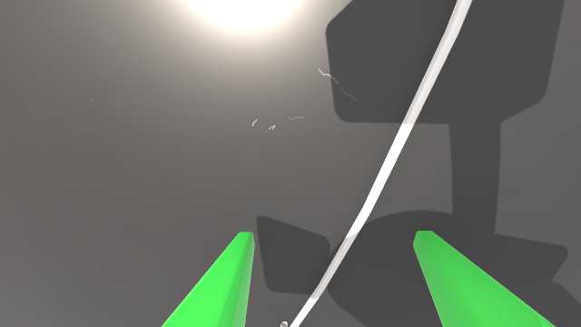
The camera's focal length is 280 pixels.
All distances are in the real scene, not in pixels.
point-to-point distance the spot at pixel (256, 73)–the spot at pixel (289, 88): 0.5 inches.
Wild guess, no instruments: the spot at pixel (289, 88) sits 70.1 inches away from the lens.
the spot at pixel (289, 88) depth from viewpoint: 3.7 inches.
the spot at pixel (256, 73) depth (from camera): 3.6 inches.
